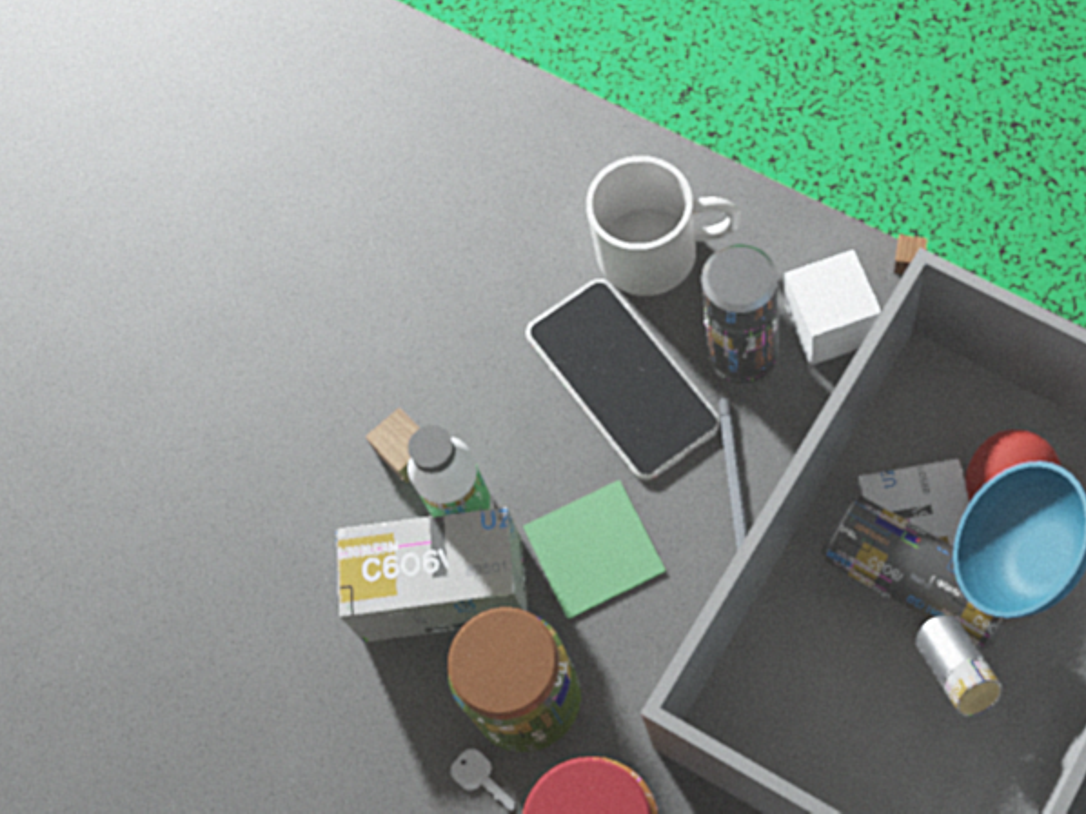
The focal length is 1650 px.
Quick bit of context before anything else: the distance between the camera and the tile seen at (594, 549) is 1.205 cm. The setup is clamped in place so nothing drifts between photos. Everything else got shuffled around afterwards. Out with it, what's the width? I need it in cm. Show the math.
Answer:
1.205 cm can't be right, so I'll go by the picture.
Distance from the camera ≈ 120.5 cm
Endpoints: (545, 573), (641, 525)
Size in pixels = √((641 - 545)² + (573 - 525)²) = 107 px
Actual size = distance from the camera × size in pixels / focal length = 120.5 × 107 / 1650 = 7.8 cm
